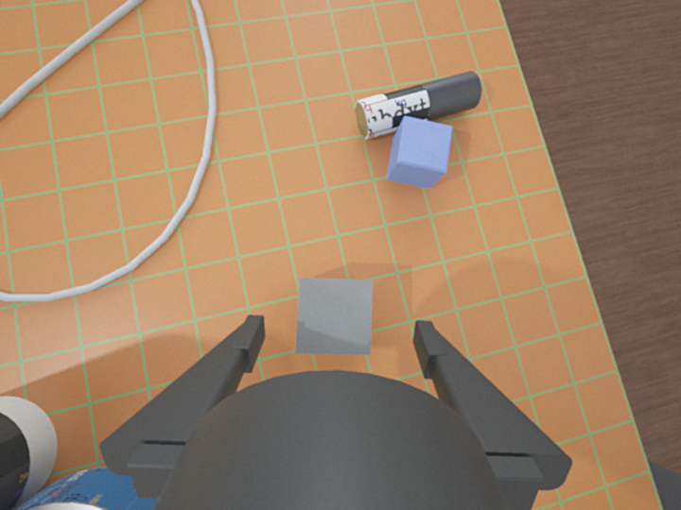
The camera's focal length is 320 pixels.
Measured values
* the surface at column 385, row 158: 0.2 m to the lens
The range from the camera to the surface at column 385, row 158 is 0.2 m.
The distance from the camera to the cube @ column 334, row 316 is 0.149 m.
